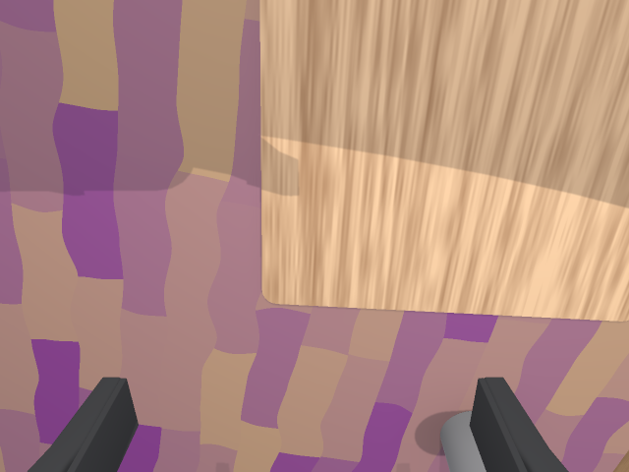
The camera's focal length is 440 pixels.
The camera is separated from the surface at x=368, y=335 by 265 mm.
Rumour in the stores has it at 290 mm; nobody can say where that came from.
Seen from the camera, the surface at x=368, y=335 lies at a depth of 265 mm.
